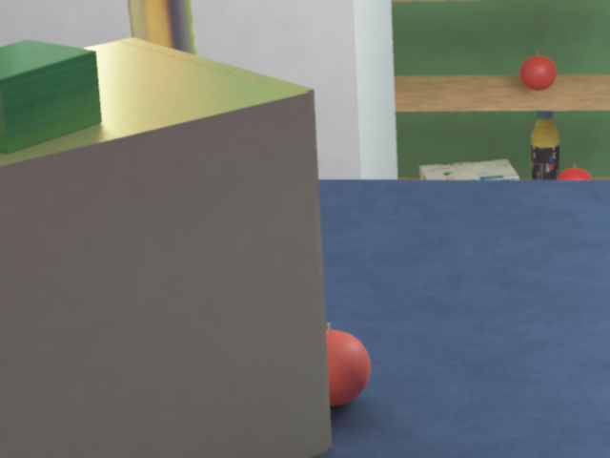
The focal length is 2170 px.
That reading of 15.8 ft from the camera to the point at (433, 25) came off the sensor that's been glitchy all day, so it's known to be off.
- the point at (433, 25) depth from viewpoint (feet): 14.3
